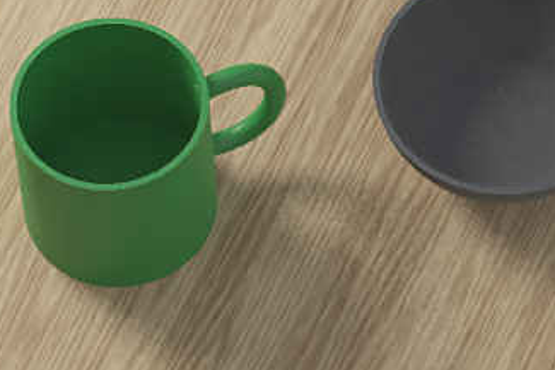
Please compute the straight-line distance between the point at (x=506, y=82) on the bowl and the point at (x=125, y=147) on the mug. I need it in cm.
About 17cm.
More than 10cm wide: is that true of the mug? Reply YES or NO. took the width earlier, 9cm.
NO.
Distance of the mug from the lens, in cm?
About 254cm.
